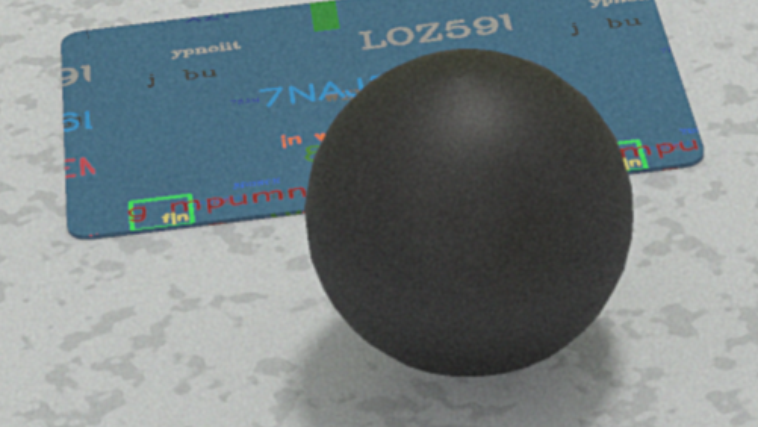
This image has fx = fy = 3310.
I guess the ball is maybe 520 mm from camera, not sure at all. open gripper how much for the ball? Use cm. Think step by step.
Distance from the camera: about 39.4 cm
Endpoints: (304, 212), (633, 212)
Apparent size = 633 - 304 = 329 px
Actual size = distance from the camera * apparent size / focal length = 39.4 * 329 / 3310 = 3.9 cm
